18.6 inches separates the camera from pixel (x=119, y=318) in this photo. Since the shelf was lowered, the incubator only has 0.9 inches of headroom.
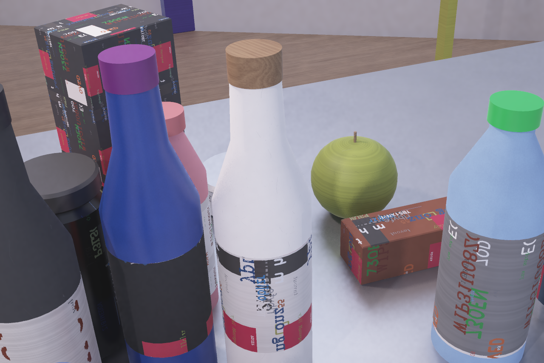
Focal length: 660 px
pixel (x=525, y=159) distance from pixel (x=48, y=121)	99.2 inches
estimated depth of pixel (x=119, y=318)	18.6 inches
